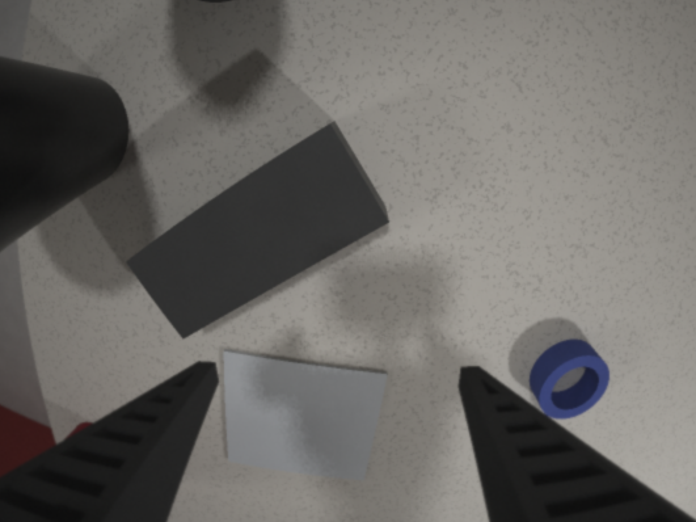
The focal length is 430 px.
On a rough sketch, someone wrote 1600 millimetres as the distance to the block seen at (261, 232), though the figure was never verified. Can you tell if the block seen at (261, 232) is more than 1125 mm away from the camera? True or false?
false

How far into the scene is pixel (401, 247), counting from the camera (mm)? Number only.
215

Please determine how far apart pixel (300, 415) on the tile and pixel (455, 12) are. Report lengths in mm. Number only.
237

